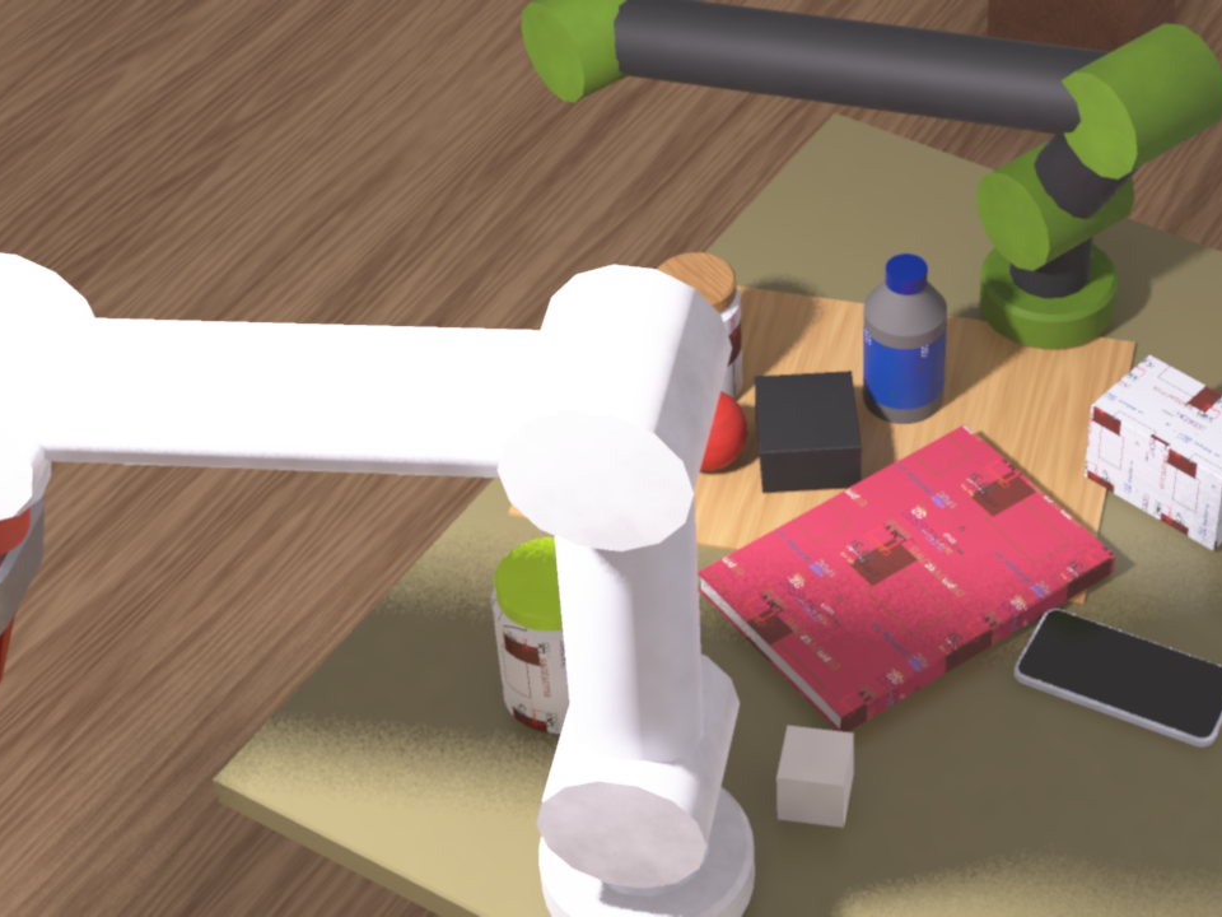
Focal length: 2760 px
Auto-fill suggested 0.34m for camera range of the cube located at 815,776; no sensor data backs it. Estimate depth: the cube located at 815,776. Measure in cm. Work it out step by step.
Actual size: about 4.6 cm
Endpoints: (778, 771), (850, 780)
Size in the image = sqrt((850 - 778)^2 + (780 - 771)^2) = 73 px
Distance from the camera = focal length * actual size / size in the image = 2760 * 4.6 / 73 = 173.9 cm
